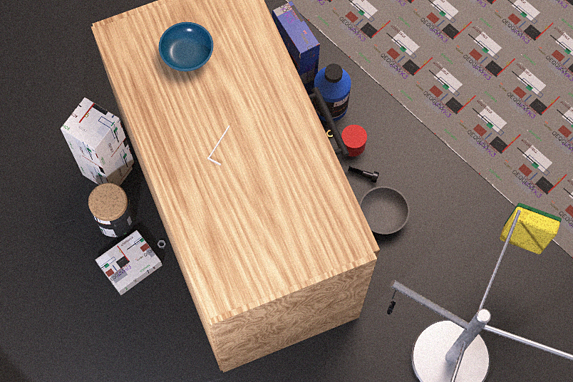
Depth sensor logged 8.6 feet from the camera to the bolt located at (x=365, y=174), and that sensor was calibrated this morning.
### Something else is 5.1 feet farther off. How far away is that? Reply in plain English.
It works out to 13.7 feet.

